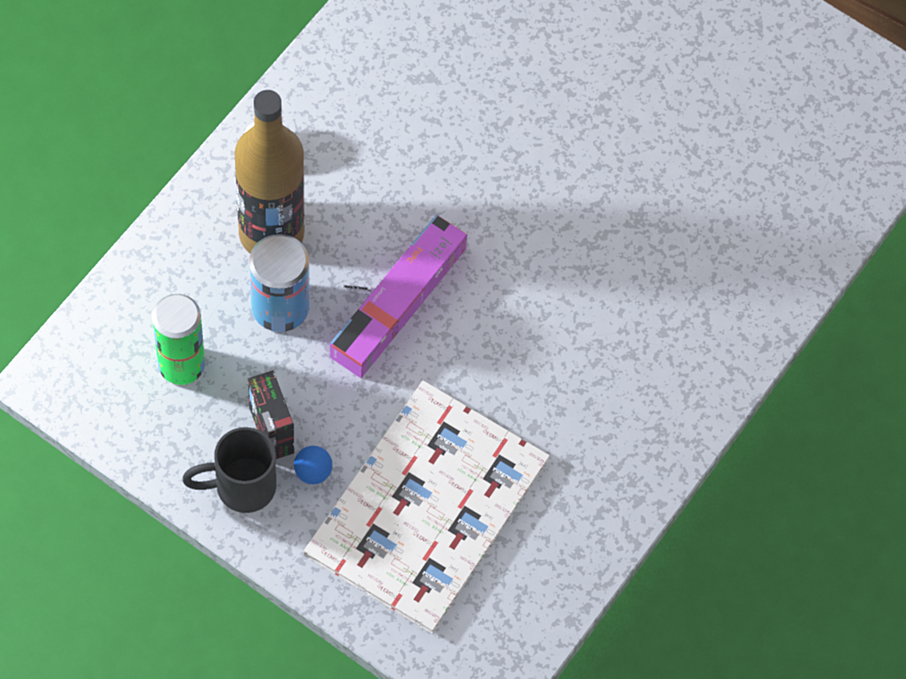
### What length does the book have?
around 24 cm

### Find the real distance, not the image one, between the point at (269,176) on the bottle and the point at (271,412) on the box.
It's about 26 cm.

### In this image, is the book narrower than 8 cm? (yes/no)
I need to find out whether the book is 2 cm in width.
no

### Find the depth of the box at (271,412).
The depth is 317 cm.

